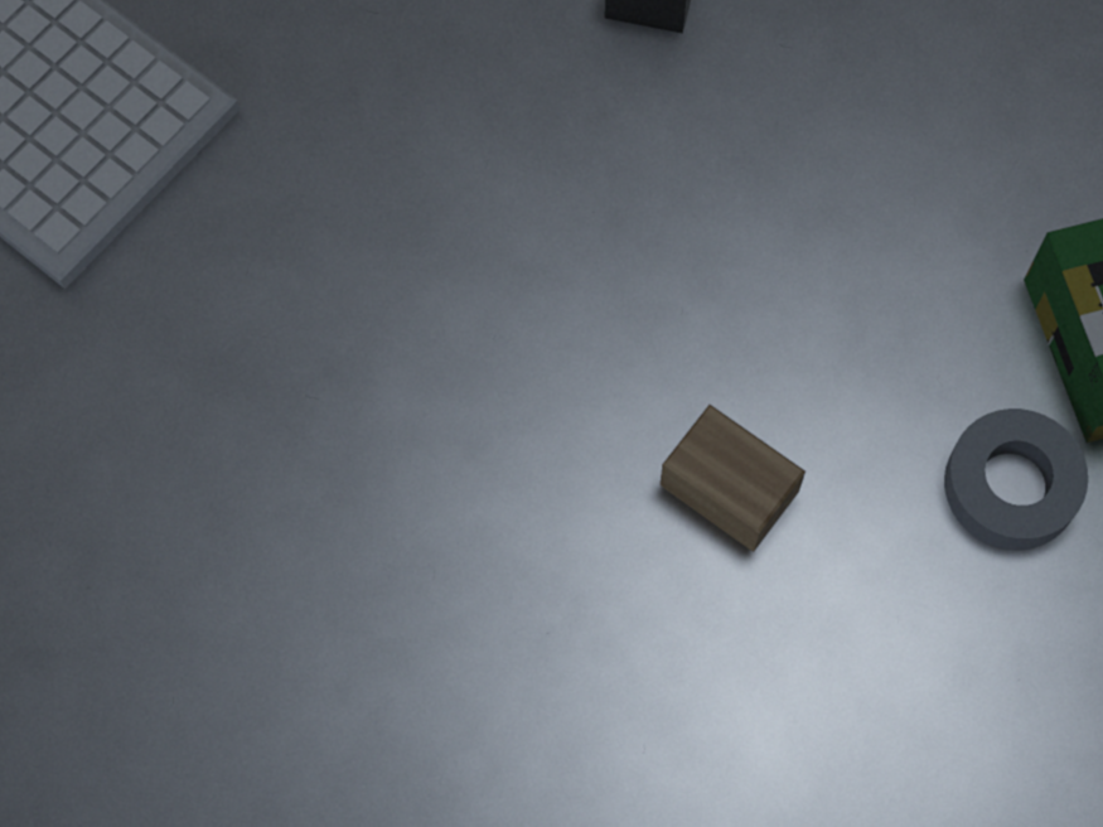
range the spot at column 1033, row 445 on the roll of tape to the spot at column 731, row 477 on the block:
15cm.
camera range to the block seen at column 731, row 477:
96cm.
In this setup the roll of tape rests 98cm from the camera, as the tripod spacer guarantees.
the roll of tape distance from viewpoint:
98cm.
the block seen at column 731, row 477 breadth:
6cm.
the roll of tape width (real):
6cm.
